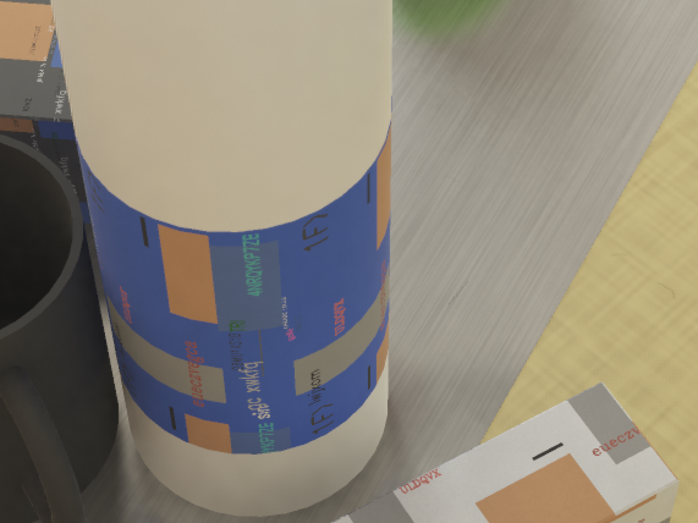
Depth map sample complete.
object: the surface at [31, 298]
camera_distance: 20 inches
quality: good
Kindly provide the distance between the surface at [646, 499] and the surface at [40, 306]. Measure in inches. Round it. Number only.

6

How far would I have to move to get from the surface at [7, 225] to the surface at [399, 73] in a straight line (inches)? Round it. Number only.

5

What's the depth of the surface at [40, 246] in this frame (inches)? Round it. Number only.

19

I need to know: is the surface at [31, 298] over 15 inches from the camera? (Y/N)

Y

